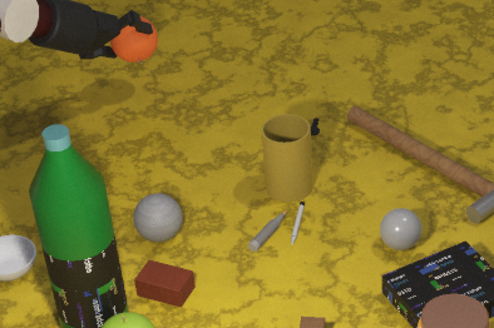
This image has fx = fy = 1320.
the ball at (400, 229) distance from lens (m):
1.75
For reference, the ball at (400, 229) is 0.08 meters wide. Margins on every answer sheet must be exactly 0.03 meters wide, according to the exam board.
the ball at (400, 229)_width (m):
0.08
